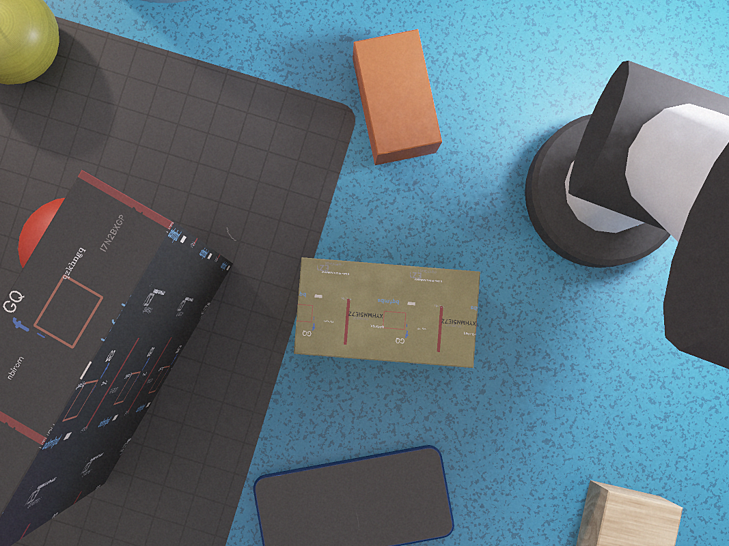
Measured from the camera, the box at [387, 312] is 72cm away.
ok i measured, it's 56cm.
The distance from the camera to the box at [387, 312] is 56cm.
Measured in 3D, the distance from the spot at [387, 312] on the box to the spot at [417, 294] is 2cm.
